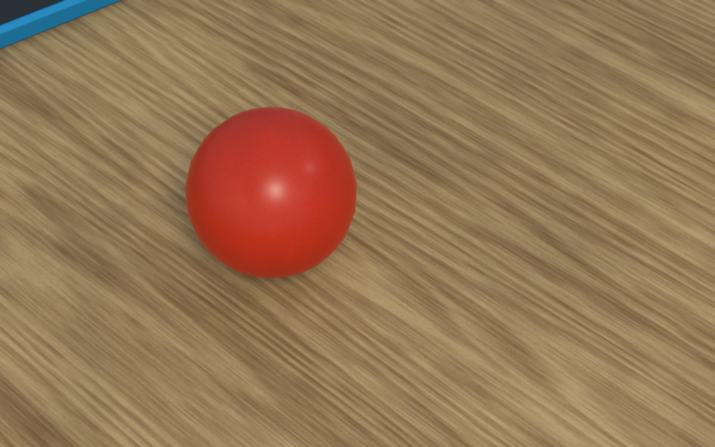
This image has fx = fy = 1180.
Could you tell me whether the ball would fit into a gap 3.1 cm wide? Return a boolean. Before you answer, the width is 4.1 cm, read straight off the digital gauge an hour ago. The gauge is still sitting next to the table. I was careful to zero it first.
false
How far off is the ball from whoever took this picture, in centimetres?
That's 27.2 cm.
